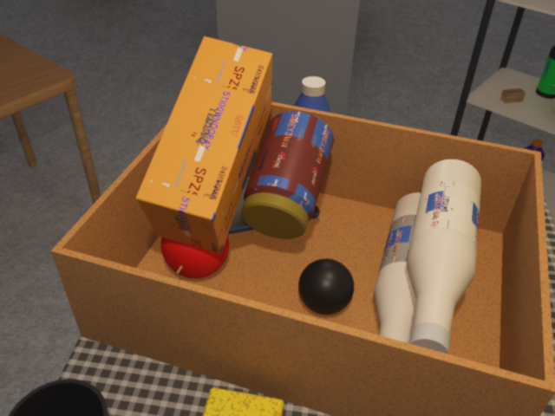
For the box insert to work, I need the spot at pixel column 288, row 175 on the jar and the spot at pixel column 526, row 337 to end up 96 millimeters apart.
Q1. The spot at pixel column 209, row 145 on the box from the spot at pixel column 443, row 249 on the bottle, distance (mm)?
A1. I'd say 222 millimeters.

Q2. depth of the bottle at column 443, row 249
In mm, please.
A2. Depth: 473 millimeters.

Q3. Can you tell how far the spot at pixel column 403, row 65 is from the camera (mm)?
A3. The depth is 2463 millimeters.

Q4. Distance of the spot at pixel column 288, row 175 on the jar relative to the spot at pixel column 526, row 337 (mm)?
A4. It's about 251 millimeters.

